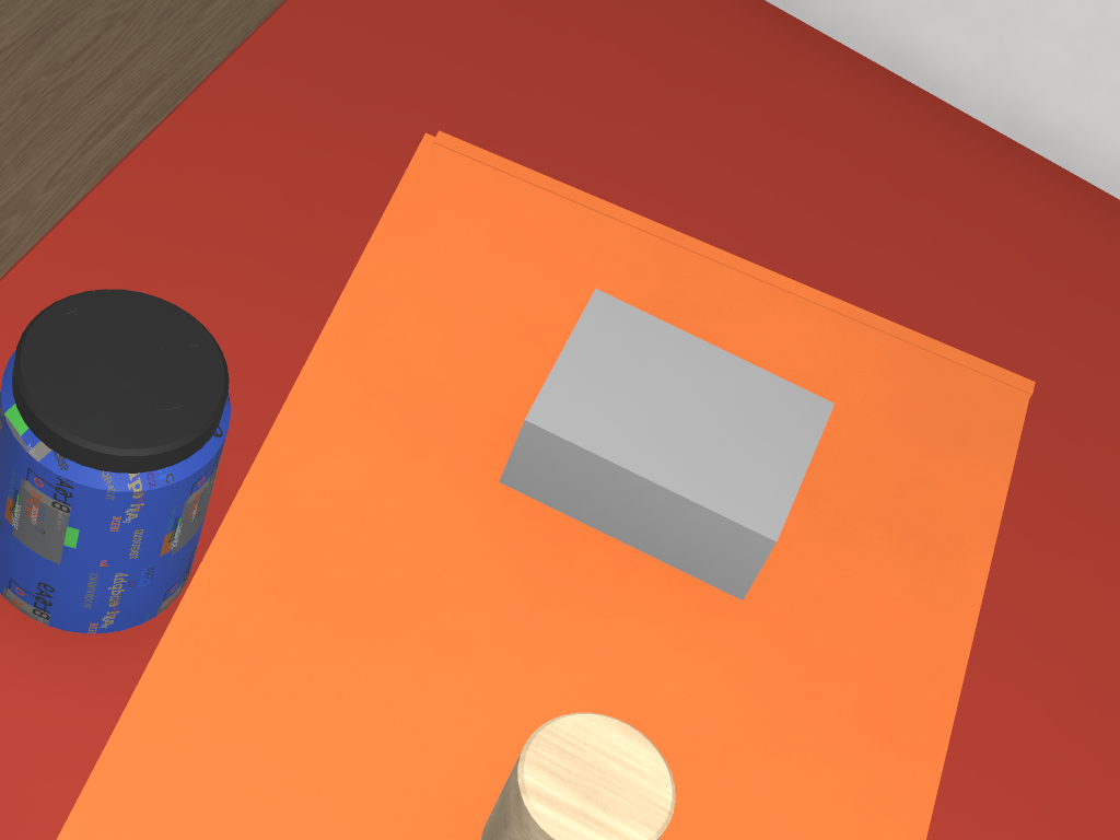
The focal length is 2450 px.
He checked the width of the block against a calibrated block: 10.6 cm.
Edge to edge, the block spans 10.6 cm.
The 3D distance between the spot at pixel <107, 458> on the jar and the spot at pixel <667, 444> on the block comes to 43.9 cm.
